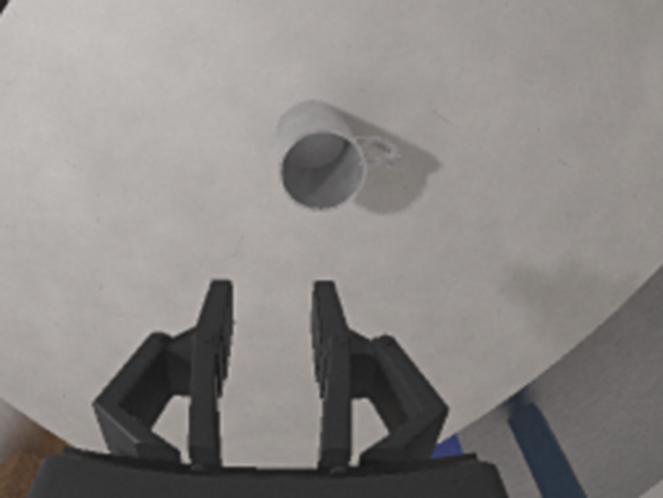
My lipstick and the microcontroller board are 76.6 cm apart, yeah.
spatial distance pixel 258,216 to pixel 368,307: 17.4 cm.
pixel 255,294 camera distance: 51.6 cm.
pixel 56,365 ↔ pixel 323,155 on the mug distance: 46 cm.
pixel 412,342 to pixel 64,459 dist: 51.9 cm.
